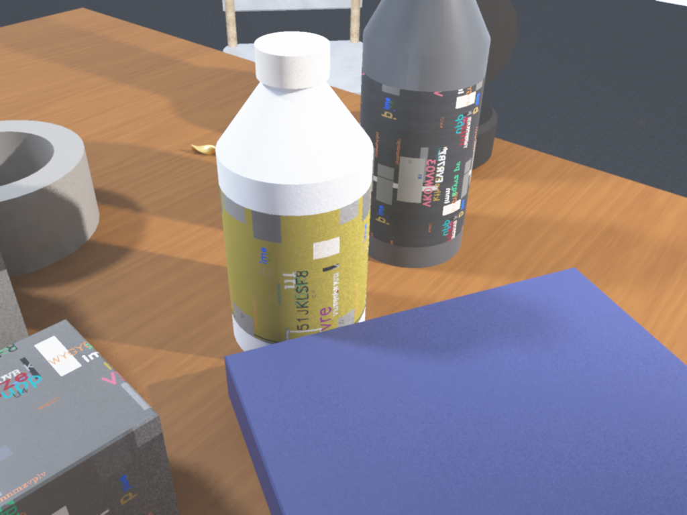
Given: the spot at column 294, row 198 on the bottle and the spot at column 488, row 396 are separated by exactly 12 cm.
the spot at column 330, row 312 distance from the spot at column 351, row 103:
34 cm
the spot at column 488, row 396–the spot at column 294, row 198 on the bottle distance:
12 cm
